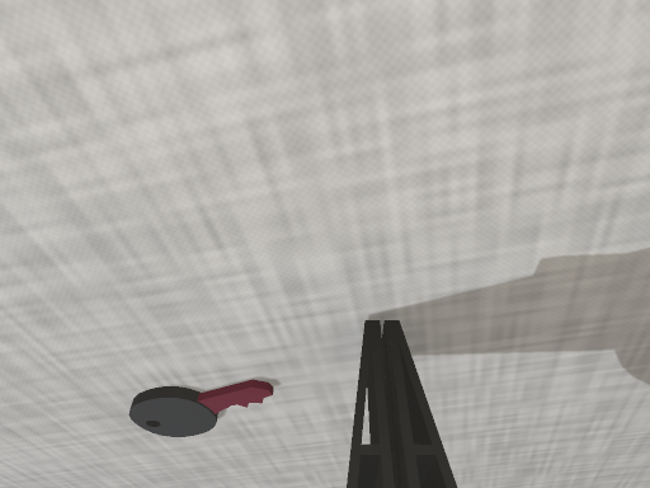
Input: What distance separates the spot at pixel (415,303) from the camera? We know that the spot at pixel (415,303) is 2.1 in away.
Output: 2.1 in
